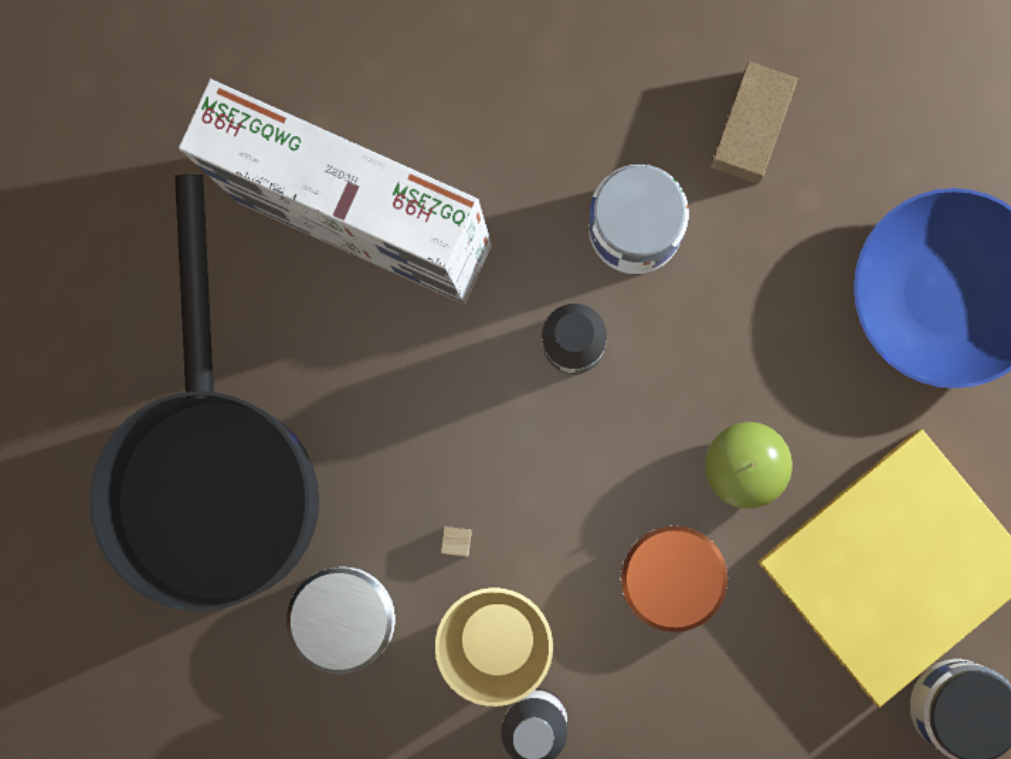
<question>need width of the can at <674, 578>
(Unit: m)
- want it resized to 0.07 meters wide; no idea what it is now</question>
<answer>0.08 meters</answer>
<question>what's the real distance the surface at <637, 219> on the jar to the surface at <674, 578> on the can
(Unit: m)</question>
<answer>0.29 meters</answer>
